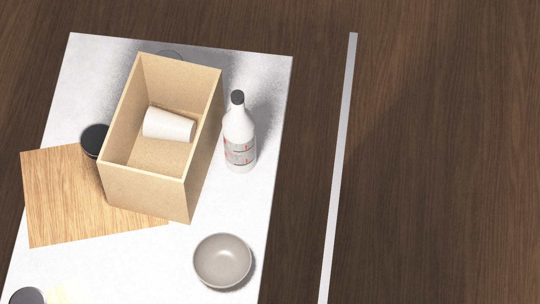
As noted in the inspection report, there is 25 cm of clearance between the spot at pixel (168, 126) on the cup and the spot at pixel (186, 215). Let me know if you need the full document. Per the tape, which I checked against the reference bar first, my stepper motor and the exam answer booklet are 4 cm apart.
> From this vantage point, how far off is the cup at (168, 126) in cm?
290 cm
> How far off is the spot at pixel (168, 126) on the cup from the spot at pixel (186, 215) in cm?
25 cm
